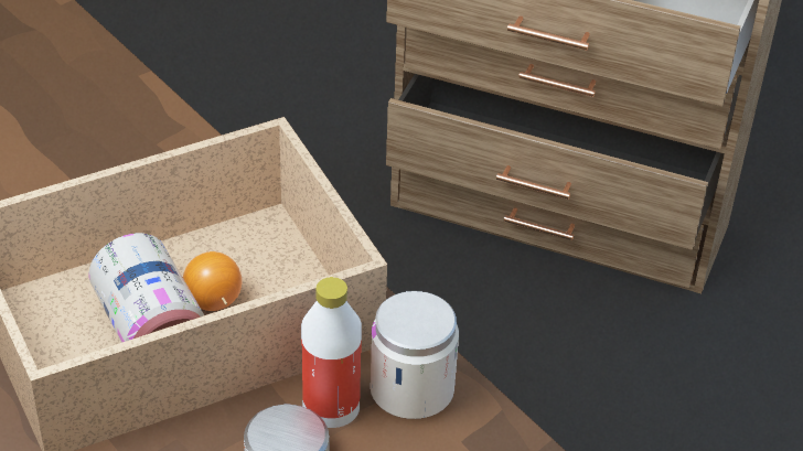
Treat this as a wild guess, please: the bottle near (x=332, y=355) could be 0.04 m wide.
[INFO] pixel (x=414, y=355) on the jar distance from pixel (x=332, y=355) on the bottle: 0.08 m
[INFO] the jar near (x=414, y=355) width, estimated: 0.08 m
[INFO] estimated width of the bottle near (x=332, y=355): 0.06 m
